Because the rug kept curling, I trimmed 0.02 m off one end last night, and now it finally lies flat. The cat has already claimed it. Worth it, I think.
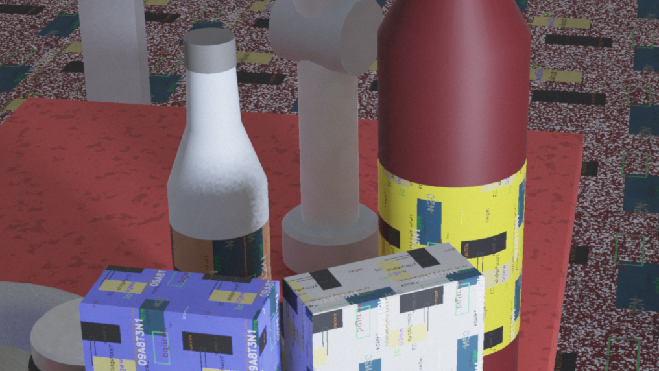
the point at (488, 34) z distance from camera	0.827 m
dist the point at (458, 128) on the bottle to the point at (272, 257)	0.305 m
